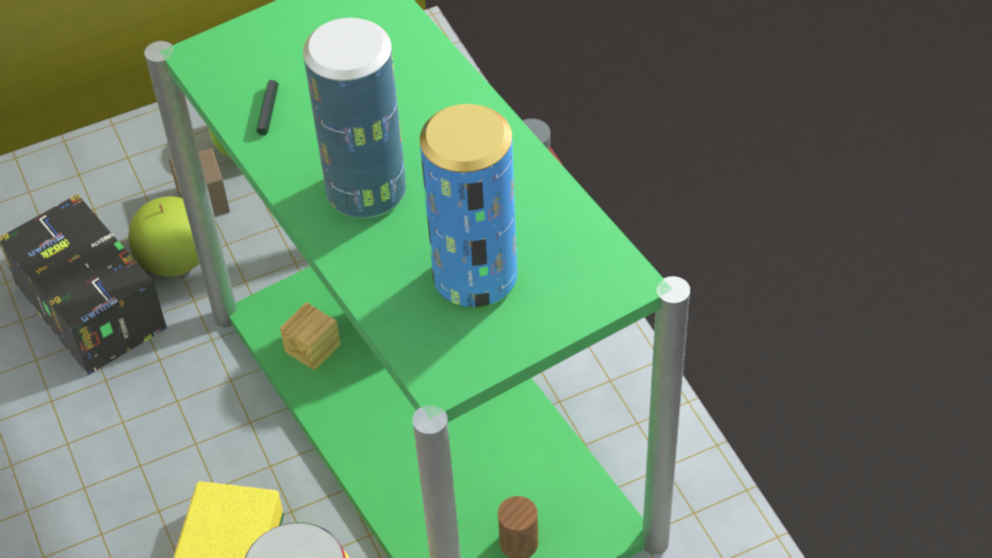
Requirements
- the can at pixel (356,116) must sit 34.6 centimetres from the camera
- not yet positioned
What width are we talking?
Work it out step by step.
Depth ≈ 108.8 cm
Opposite edges: (314, 125), (397, 111)
Size in the image = √((397 - 314)² + (125 - 111)²) = 84 px
Focal length ≈ 1760 px
Physical size = depth · size in the image / focal length = 108.8 · 84 / 1760 = 5.2 cm
